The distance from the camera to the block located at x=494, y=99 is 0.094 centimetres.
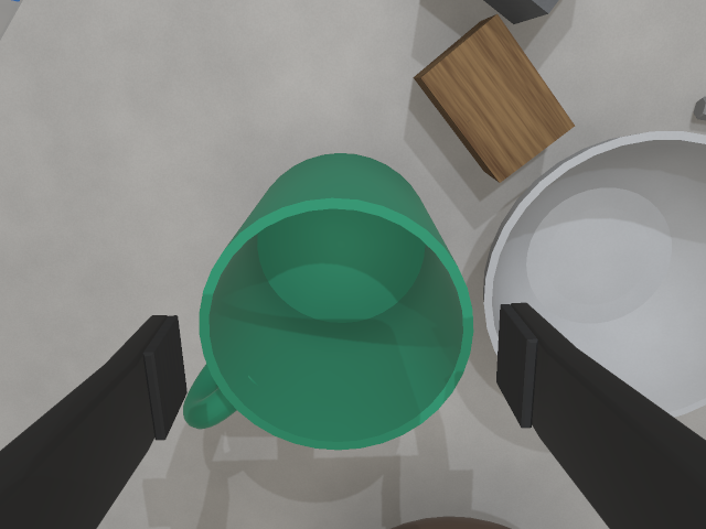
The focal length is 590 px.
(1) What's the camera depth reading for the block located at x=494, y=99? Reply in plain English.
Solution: I think there's been a mix-up: it looks like 21.8 centimetres, not 0.094 centimetres.
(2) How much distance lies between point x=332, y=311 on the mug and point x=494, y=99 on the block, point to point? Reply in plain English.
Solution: Estimated: 11.6 centimetres.
